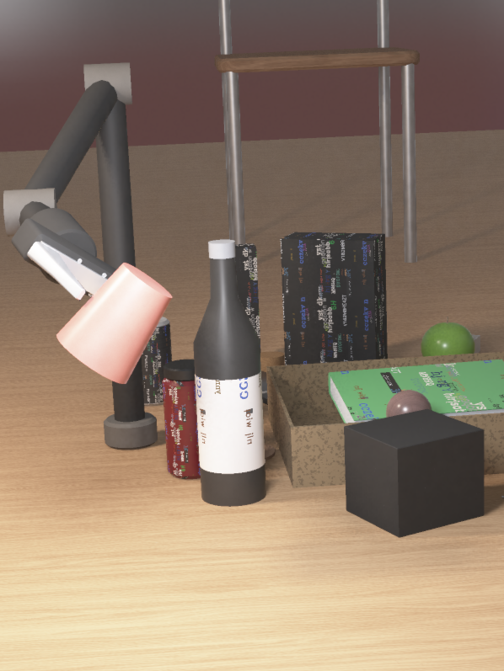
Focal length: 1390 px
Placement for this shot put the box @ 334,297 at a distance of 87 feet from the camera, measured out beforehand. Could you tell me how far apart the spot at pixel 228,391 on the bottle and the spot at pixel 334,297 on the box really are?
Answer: 1.8 feet
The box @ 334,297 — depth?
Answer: About 6.8 feet, going by the photo. Is 87 feet a typo?
